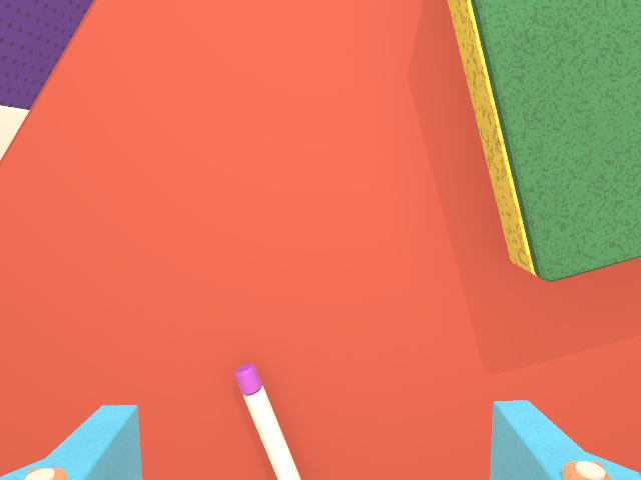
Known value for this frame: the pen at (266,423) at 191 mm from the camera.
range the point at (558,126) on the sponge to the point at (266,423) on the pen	148 mm
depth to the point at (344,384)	197 mm
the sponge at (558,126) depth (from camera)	151 mm
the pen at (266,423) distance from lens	191 mm
